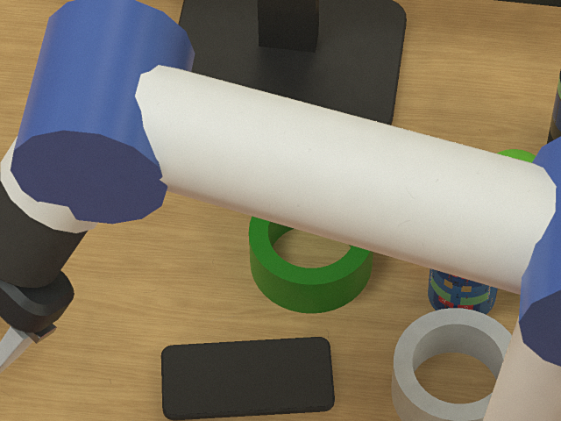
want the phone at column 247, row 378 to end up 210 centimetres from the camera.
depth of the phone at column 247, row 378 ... 153.4 centimetres
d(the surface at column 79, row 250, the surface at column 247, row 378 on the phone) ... 20.5 centimetres
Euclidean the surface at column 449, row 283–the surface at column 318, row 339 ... 12.5 centimetres
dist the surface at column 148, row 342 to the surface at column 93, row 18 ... 55.3 centimetres
